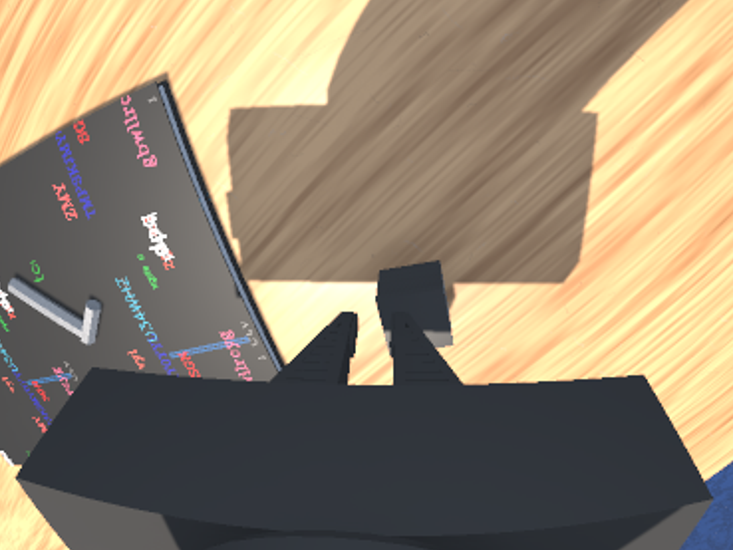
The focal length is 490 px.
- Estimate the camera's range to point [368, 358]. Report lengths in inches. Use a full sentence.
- The distance between the lens and point [368, 358] is 8.1 inches.
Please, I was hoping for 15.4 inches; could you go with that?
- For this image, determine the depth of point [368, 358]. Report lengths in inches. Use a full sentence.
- The camera is separated from point [368, 358] by 8.1 inches.
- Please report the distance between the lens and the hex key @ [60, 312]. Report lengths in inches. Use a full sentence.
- The hex key @ [60, 312] has a depth from the camera of 7.7 inches.
